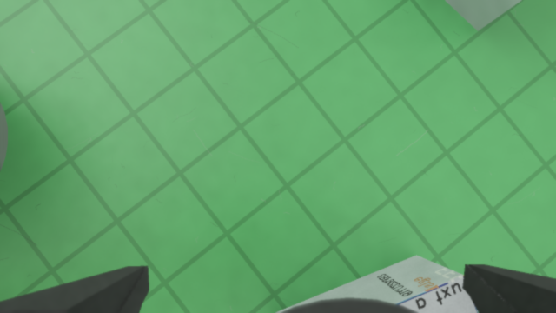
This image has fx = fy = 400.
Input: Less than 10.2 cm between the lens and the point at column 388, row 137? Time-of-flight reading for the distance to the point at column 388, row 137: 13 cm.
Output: No
